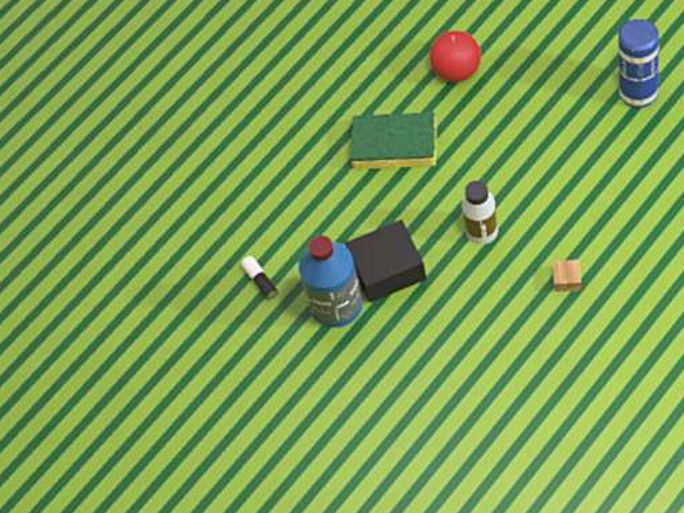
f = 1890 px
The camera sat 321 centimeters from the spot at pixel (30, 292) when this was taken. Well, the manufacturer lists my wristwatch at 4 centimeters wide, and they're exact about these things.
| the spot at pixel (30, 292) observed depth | 321 centimeters |
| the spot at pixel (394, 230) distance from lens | 311 centimeters |
